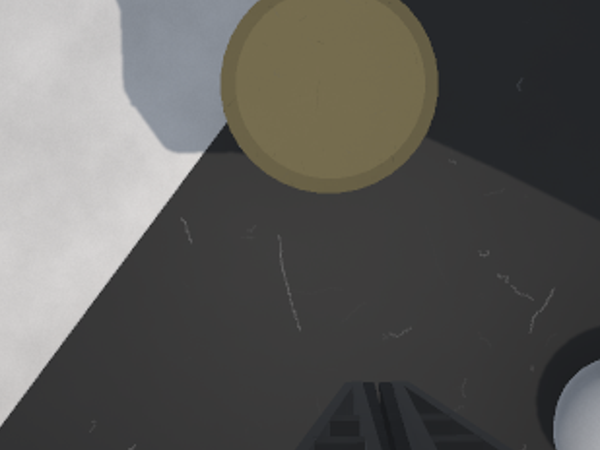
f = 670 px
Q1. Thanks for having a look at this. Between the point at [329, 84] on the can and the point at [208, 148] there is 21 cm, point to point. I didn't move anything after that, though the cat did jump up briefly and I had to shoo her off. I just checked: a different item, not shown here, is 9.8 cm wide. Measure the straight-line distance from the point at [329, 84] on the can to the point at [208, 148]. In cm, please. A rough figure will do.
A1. The distance from the point at [329, 84] on the can to the point at [208, 148] is 21 cm.

